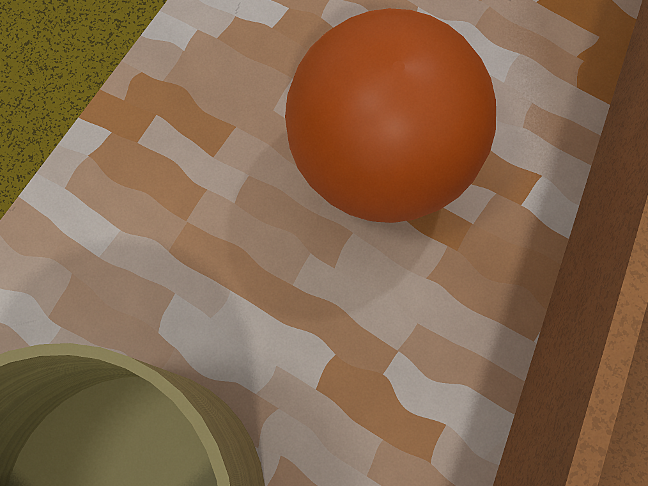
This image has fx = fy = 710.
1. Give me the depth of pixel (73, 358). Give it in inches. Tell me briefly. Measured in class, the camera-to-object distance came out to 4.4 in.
The z-distance from the camera to pixel (73, 358) is 4.4 in.
